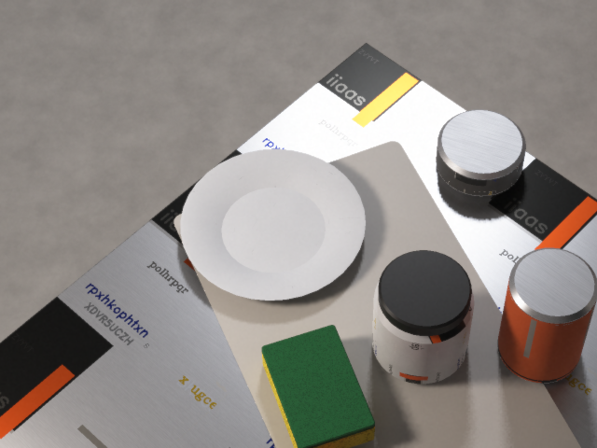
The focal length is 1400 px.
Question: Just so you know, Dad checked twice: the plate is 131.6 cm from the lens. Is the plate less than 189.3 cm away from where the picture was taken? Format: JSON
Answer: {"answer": true}

